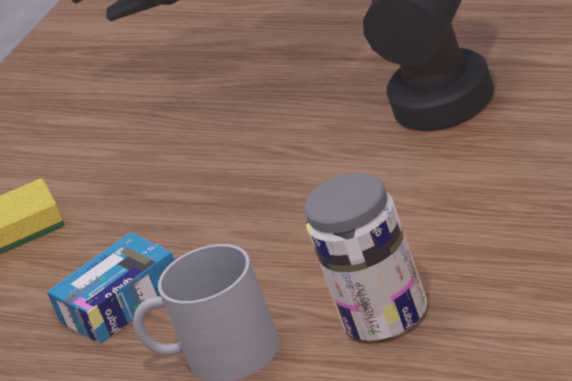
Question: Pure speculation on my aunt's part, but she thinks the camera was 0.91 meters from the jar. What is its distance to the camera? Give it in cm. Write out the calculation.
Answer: Real size ≈ 15.8 cm
Edges: (336, 177), (394, 336)
Size in the image = √((394 - 336)² + (336 - 177)²) = 169 px
Focal length ≈ 2900 px
Distance = focal length · real size / size in the image = 2900 · 15.8 / 169 = 271.1 cm
